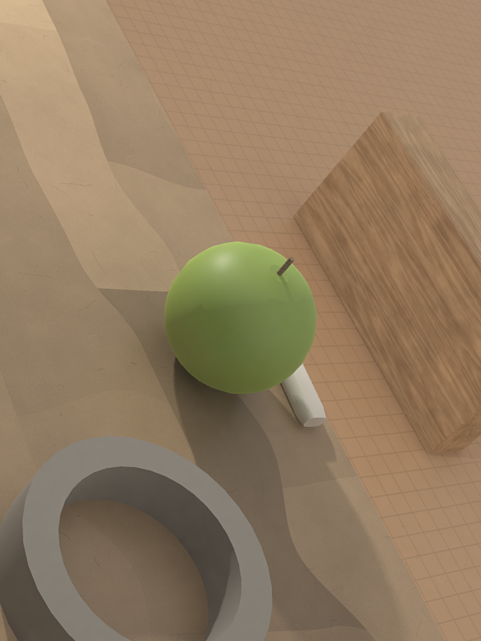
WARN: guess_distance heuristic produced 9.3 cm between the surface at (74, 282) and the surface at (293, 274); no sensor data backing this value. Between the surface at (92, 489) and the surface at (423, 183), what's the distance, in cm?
Approximately 168.1 cm.
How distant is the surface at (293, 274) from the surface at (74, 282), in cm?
Approximately 9.9 cm.
